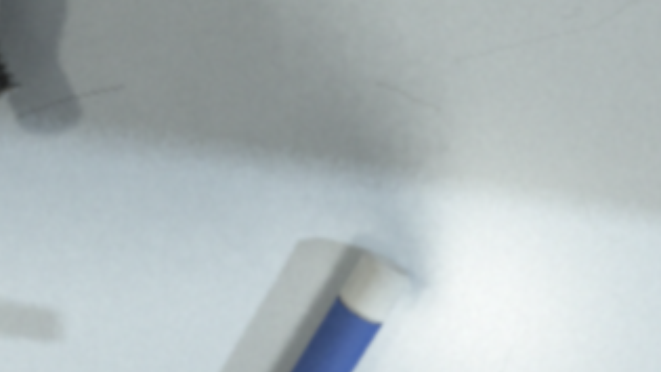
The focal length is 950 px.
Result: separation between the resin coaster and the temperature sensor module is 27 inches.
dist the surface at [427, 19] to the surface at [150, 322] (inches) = 3
